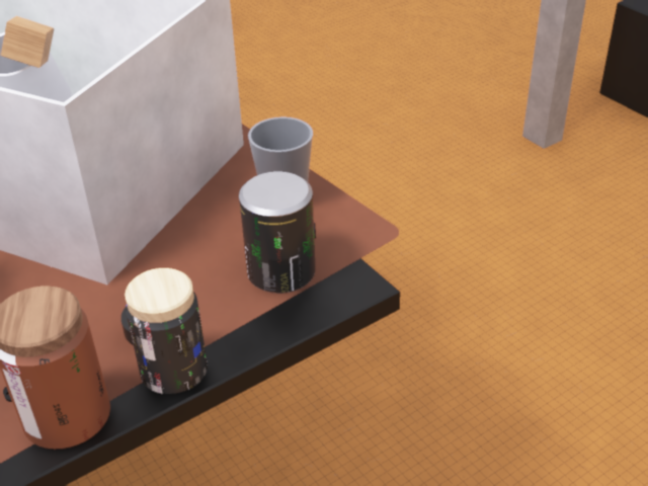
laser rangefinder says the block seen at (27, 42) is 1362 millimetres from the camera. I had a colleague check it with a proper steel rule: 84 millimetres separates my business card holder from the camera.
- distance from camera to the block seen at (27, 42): 1362 millimetres
